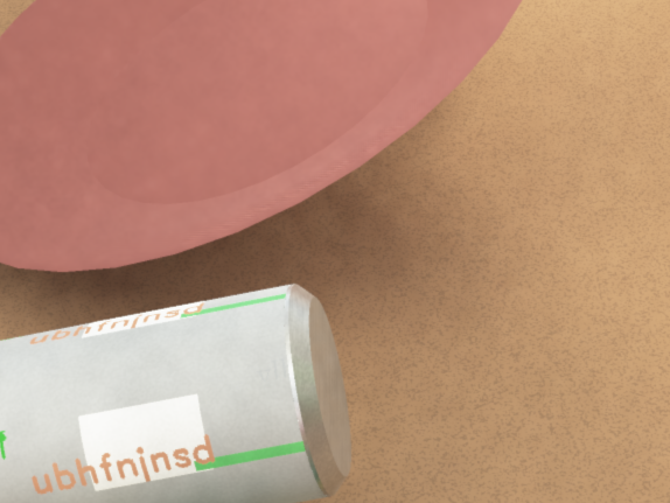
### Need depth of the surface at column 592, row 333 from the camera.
~19.8 in

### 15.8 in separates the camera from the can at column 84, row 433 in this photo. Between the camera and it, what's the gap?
15.8 in

